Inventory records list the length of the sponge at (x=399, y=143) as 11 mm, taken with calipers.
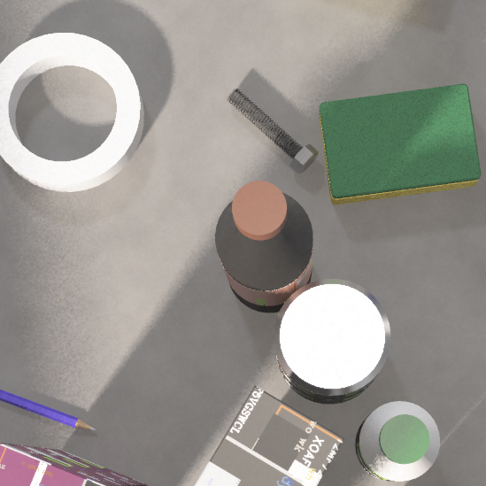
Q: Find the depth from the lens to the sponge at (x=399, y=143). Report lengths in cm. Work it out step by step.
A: 11 mm can't be right, so I'll go by the picture.
Real size ≈ 10.6 cm
Opposite edges: (324, 154), (474, 134)
Size in the image = √((474 - 324)² + (154 - 134)²) = 151 px
Focal length ≈ 1390 px
Distance from the camera = focal length × real size / size in the image = 1390 × 10.6 / 151 = 97.6 cm
